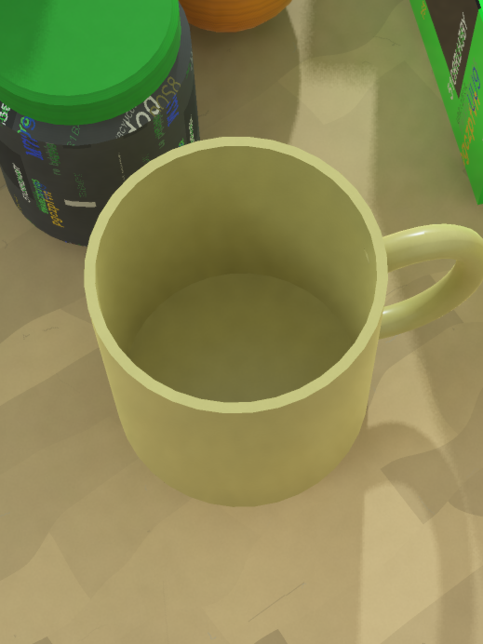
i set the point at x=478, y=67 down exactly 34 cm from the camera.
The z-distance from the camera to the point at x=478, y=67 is 34 cm.
